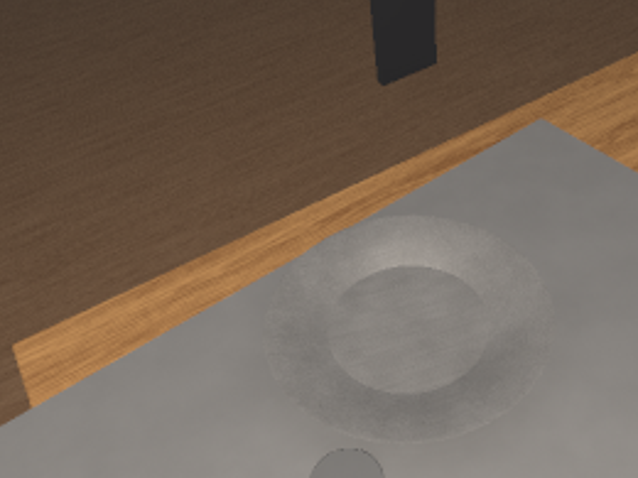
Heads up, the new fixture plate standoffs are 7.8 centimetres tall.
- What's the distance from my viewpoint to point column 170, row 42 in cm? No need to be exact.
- 240 centimetres
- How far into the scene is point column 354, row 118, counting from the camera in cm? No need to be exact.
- 189 centimetres
